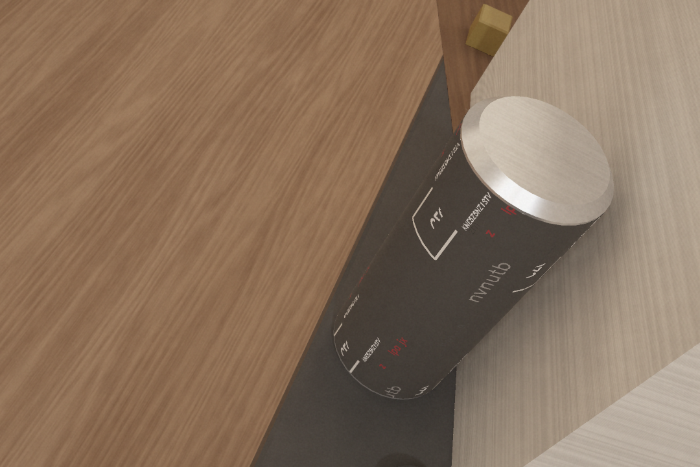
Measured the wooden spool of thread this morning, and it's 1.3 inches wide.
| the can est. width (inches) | 2 |
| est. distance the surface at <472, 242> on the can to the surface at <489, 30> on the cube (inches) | 11 |
